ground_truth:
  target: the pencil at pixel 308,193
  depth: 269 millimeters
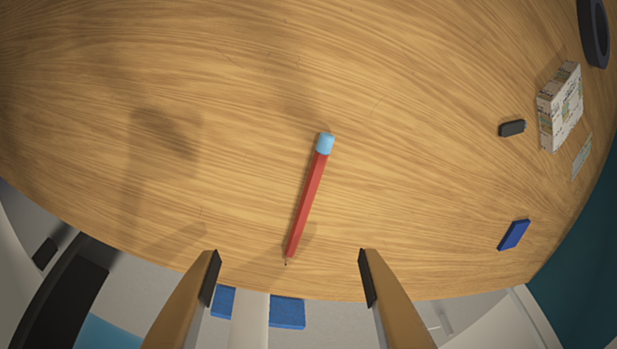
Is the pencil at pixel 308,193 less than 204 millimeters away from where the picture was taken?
no
